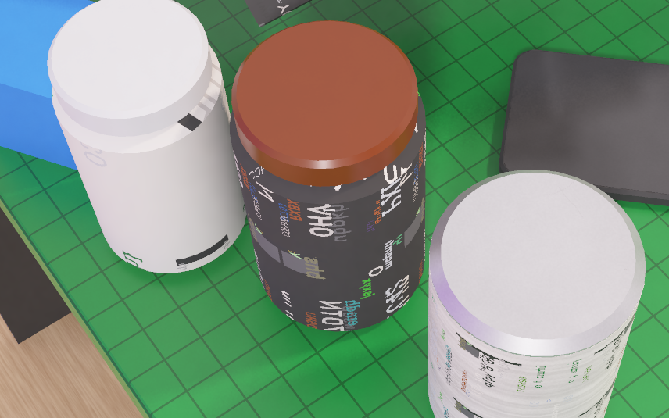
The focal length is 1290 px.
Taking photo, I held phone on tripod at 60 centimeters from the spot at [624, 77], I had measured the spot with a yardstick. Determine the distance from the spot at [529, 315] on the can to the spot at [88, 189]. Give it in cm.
19.9 centimeters
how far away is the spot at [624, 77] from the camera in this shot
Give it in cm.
Using the given value, 60 centimeters.
